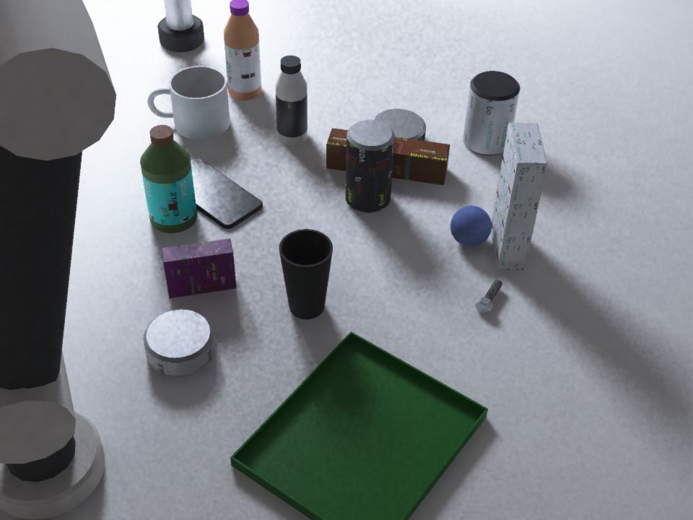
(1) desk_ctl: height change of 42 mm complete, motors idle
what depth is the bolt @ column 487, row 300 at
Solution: 1244 mm
